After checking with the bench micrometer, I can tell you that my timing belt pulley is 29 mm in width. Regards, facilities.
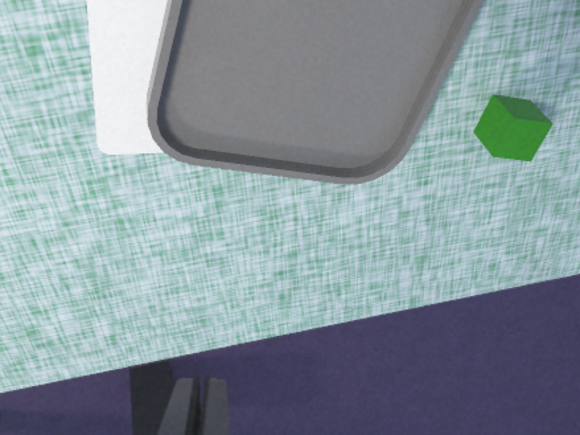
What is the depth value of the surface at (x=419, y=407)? roughly 2428 mm
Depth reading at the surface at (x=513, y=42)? roughly 447 mm
